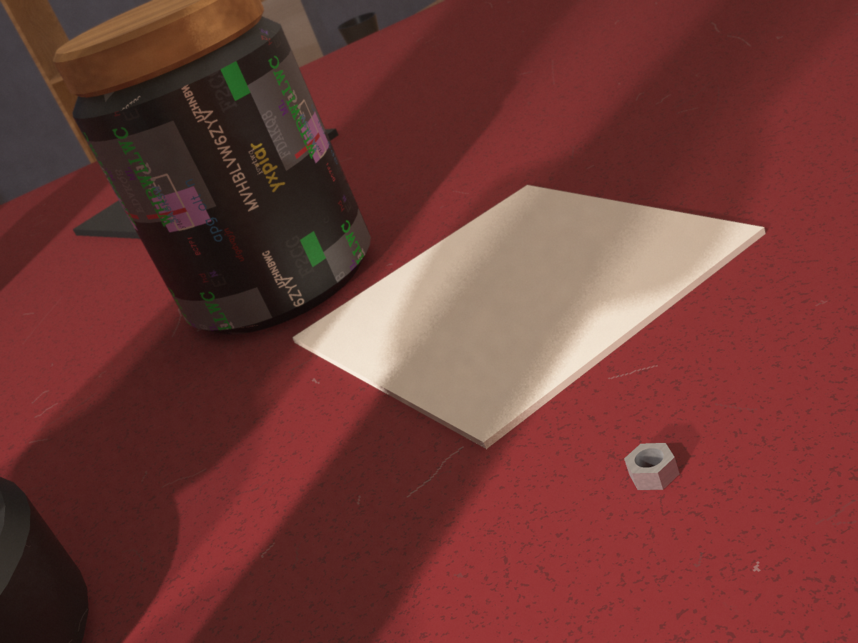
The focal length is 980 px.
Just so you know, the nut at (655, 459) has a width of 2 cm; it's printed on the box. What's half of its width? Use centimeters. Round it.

1 cm

